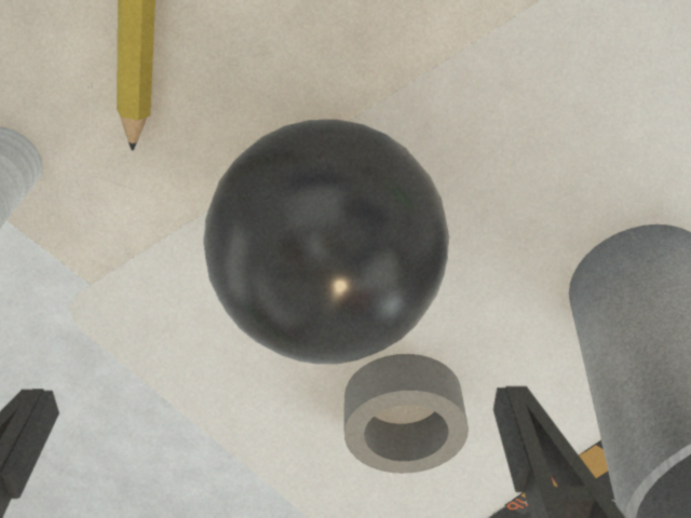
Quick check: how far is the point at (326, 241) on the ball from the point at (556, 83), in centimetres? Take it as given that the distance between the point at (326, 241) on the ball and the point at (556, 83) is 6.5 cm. 6.5 cm.
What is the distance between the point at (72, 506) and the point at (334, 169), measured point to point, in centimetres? ~105.9 cm.
